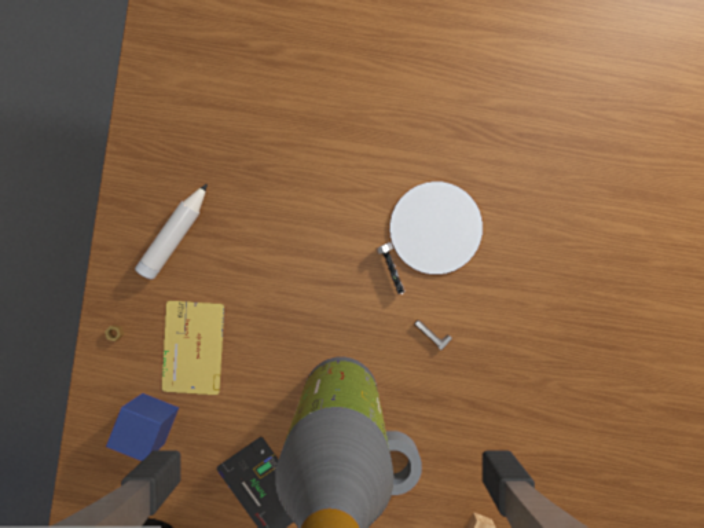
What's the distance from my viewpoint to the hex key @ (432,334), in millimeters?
381 millimeters
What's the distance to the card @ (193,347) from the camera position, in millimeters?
386 millimeters
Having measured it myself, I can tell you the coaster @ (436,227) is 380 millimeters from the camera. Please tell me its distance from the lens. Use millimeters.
380 millimeters
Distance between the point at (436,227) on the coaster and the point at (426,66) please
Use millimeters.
149 millimeters
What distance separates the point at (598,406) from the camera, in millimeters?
389 millimeters
